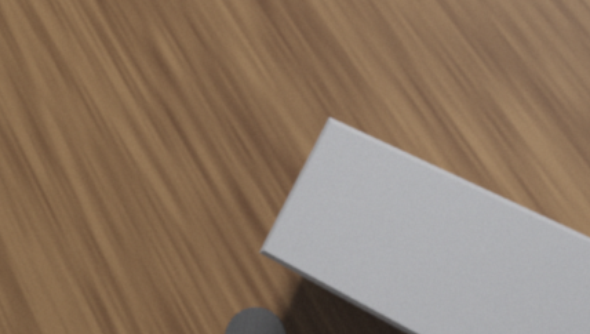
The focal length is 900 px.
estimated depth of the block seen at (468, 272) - 26 centimetres
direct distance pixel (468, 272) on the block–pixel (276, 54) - 13.4 centimetres
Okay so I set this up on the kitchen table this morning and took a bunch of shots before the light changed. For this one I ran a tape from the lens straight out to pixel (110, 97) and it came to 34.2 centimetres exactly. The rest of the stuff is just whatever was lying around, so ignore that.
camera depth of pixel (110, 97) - 34.2 centimetres
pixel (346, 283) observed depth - 24.7 centimetres
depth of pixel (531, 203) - 30 centimetres
